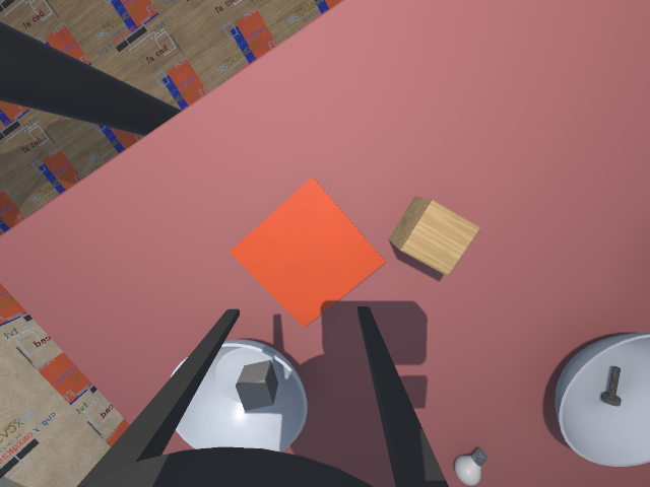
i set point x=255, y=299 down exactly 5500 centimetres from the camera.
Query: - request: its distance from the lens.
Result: 5500 centimetres can't be right. It looks like about 27.6 centimetres.
